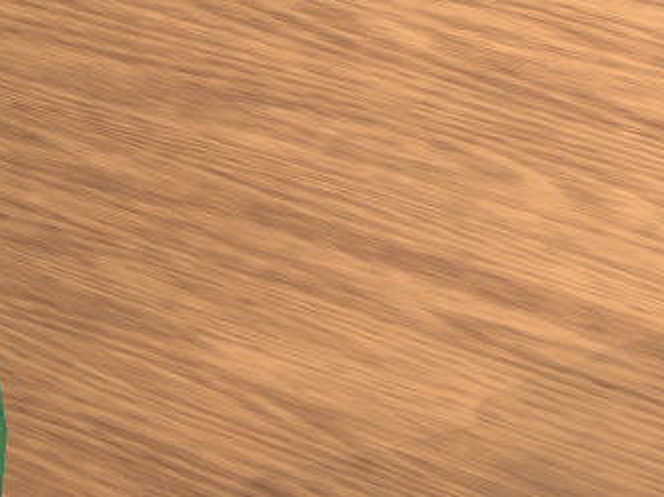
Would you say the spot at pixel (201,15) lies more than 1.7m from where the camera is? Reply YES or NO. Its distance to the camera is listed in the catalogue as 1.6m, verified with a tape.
NO

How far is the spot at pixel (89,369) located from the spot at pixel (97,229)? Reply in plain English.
Between the spot at pixel (89,369) and the spot at pixel (97,229), the distance is 0.1m.

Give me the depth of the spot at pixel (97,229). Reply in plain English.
The range from the camera to the spot at pixel (97,229) is 1.5m.

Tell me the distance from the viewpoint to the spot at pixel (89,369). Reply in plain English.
The camera sees the spot at pixel (89,369) at a depth of 1.4m.

